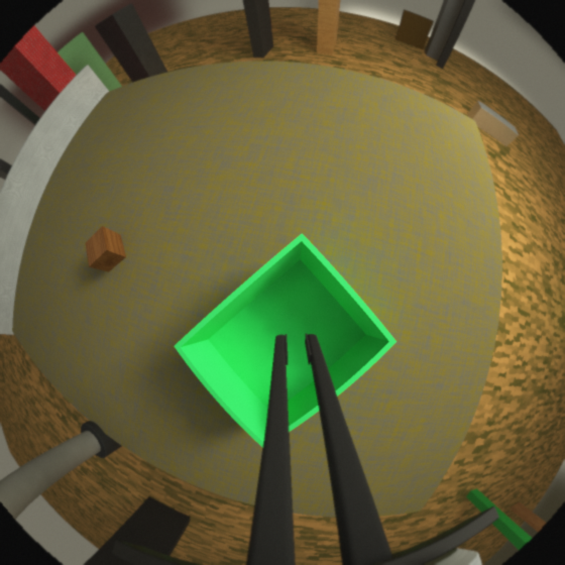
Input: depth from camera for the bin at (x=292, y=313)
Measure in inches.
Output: 11.6 inches
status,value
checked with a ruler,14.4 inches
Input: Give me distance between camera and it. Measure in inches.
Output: 14.4 inches
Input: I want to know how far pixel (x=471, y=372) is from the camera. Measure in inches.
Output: 12.9 inches
